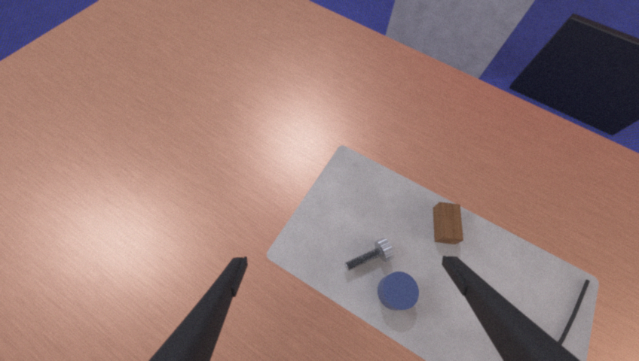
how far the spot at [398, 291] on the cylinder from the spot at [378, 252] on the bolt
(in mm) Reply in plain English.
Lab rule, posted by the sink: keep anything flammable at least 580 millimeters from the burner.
approx 51 millimeters

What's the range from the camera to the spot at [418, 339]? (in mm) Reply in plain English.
345 millimeters or so.

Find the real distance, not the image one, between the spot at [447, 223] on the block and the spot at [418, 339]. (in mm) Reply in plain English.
It comes to 146 millimeters.

